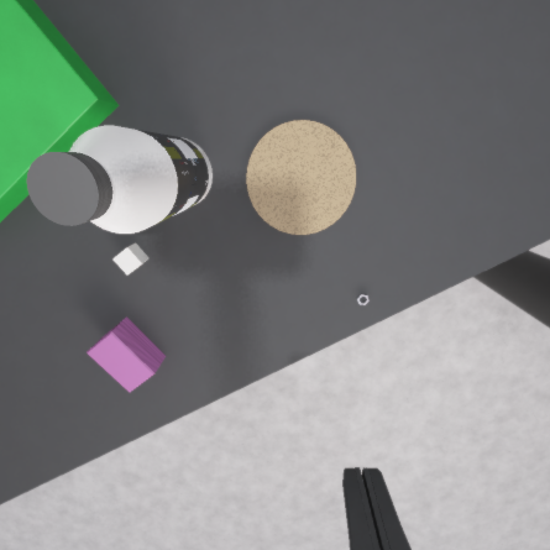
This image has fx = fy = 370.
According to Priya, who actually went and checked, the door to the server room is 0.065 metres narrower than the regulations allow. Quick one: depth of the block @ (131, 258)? 0.324 metres
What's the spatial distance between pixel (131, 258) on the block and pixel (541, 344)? 1.521 metres
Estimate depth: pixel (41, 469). 0.425 metres
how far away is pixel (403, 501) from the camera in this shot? 1.585 metres
